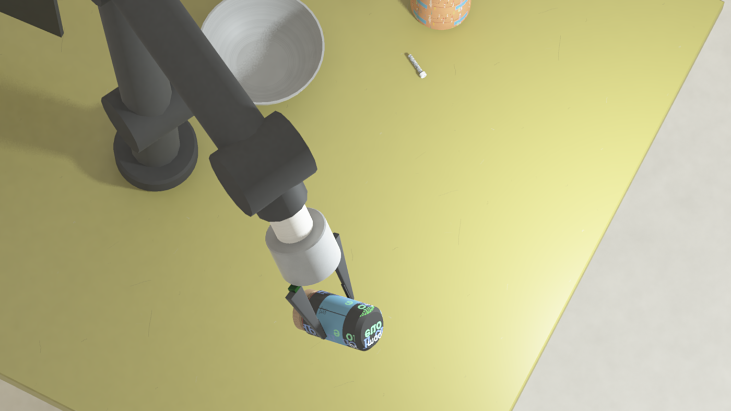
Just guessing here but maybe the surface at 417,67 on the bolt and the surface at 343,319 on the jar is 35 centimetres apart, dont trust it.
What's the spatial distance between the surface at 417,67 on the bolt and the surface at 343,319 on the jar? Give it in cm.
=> 61 centimetres
